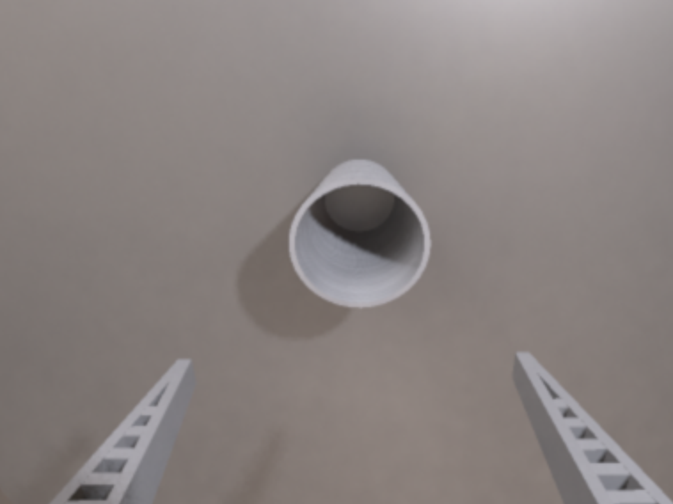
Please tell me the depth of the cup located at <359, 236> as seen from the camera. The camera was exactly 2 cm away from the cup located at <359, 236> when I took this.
That 2 cm doesn't fit this picture. I'd estimate 34.3 cm.
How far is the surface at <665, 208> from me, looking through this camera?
33.7 cm
